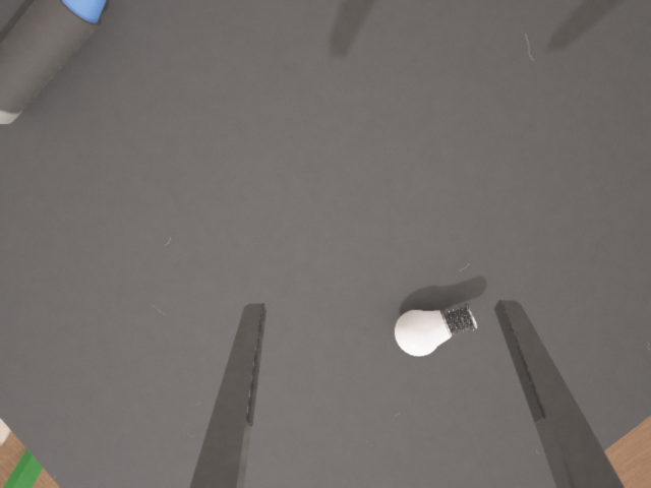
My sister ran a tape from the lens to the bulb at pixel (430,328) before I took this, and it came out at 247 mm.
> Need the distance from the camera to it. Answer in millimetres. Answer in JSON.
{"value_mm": 247}
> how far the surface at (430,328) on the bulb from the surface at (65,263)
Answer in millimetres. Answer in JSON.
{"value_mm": 252}
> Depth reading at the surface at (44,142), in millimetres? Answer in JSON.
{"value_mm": 191}
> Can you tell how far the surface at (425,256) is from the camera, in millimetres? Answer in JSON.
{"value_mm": 239}
